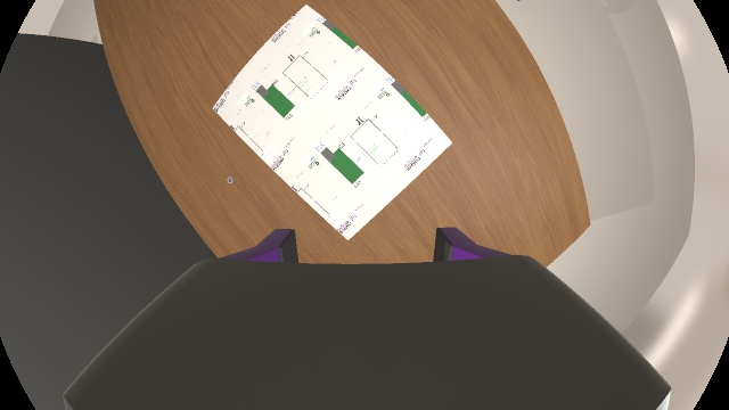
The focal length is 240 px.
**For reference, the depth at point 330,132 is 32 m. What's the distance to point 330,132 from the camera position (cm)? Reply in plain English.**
32 m can't be right. It looks like about 31.5 centimeters.

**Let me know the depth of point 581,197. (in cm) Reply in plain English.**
34.3 centimeters, roughly.

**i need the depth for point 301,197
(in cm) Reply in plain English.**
About 34.1 centimeters from the camera.

